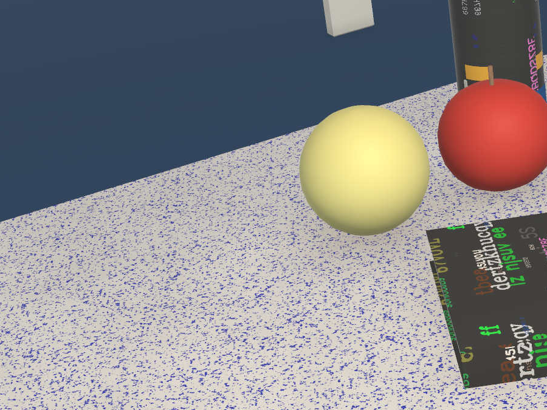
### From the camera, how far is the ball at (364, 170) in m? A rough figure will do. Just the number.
0.72

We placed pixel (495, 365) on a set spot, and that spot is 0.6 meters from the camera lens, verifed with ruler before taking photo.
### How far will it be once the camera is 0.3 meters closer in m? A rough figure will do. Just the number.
0.3

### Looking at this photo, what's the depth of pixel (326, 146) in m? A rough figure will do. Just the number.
0.72

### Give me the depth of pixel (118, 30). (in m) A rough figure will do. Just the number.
4.34

